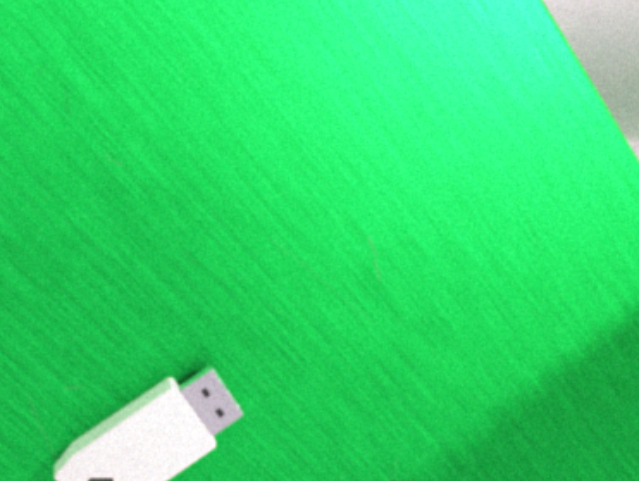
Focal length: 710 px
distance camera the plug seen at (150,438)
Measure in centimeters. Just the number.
15.7
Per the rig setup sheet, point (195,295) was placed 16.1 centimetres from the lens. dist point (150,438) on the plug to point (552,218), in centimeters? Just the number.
11.4
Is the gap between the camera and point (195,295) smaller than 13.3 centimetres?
Nope
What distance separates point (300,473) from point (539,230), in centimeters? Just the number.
8.7
